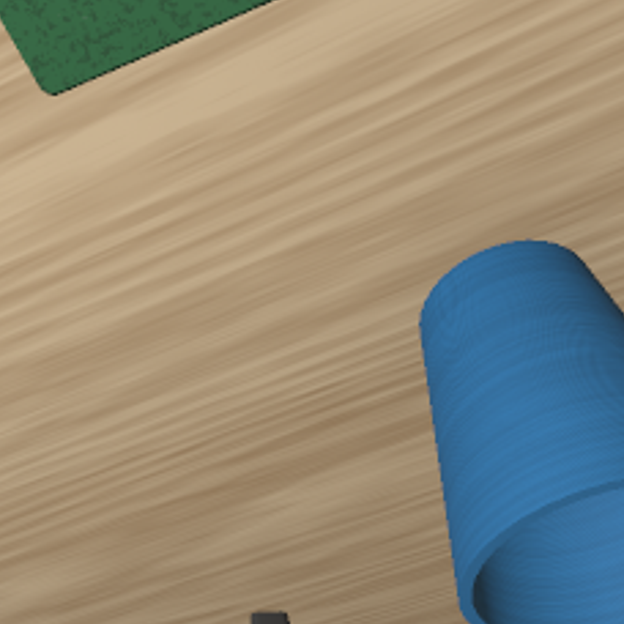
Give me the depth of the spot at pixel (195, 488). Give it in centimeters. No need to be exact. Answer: Roughly 31 cm.
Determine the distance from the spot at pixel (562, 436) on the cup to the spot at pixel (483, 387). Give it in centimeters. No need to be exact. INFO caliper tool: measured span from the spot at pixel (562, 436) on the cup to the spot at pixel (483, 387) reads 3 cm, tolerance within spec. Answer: 3 cm.
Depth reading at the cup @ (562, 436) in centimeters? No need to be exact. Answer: Roughly 22 cm.
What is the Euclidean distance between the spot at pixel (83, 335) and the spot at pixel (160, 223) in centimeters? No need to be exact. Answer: Roughly 5 cm.
